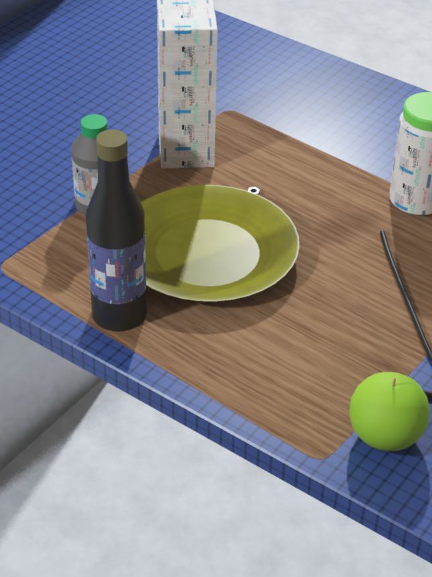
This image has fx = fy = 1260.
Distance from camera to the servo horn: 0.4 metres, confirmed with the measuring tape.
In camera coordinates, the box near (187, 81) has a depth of 1.5 metres.
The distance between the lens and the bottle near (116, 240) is 1.3 metres.
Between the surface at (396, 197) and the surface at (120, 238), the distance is 0.4 metres.
